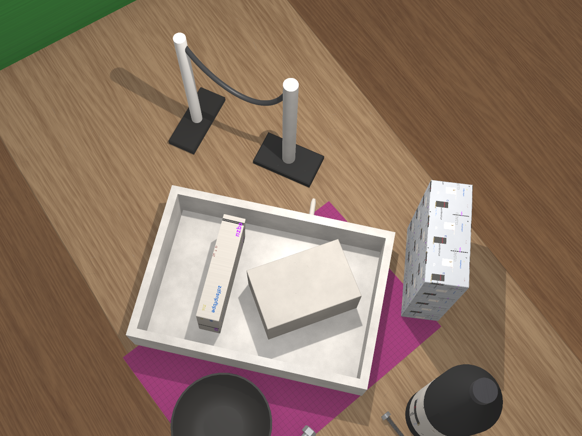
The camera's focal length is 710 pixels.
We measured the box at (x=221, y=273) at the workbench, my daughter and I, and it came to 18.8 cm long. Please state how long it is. 18.8 cm
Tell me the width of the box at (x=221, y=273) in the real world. 4.2 cm
